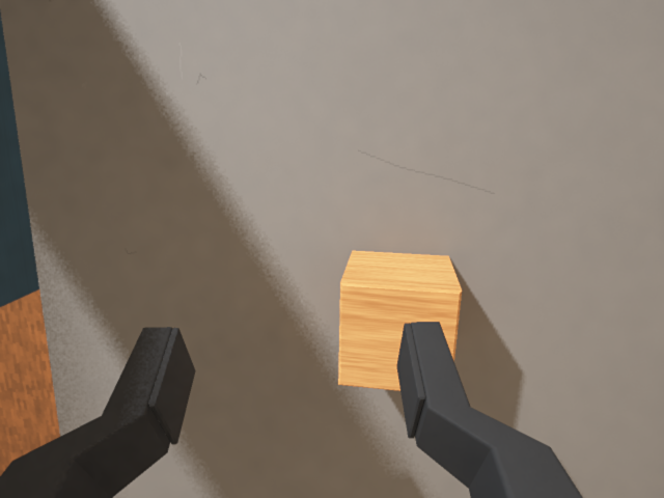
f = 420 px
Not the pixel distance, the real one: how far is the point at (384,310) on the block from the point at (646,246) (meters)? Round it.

About 0.12 m.

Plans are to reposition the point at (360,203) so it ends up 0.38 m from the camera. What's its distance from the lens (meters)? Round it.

I'd say 0.19 m.

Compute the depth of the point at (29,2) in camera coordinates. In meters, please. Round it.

About 0.19 m from the camera.

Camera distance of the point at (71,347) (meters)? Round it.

Around 0.24 m.

